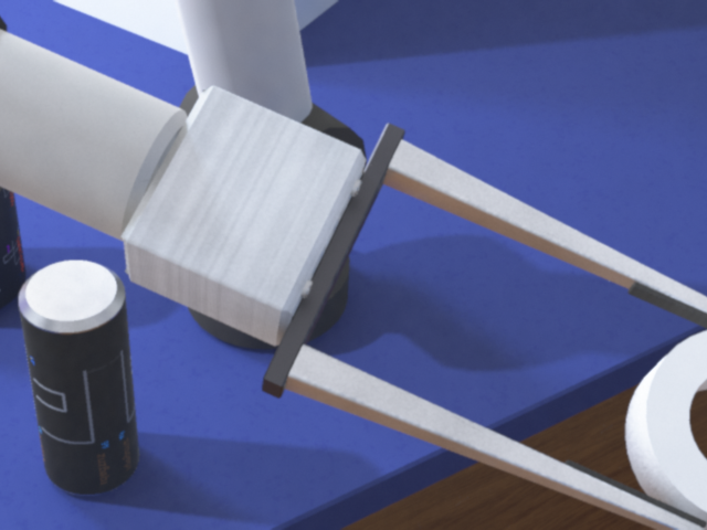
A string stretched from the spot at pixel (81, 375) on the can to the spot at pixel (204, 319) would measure 165 mm.
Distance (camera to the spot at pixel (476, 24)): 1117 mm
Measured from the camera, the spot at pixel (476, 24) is 1117 mm away.
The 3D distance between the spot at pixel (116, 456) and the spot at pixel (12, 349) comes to 133 mm.
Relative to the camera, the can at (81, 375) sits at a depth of 675 mm.
